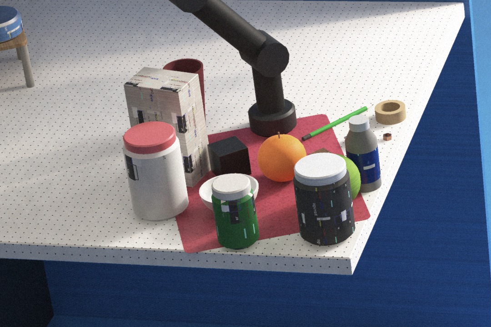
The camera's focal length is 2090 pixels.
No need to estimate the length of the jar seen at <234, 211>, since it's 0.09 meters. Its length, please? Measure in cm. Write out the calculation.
Actual size ≈ 9.0 cm, as given
No estimate is needed, so the answer is 9.0 cm.
